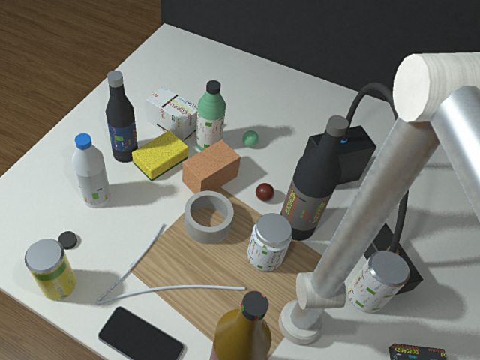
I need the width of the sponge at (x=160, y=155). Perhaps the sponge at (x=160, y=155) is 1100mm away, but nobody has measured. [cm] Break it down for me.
Distance from the camera ~ 100.0 cm
Edges: (151, 140), (169, 169)
Size in the image = sqrt((169 - 151)**2 + (169 - 140)**2) = 34 px
Focal length ~ 440 px
Real size = distance from the camera * size in the image / focal length = 100.0 * 34 / 440 = 7.7 cm
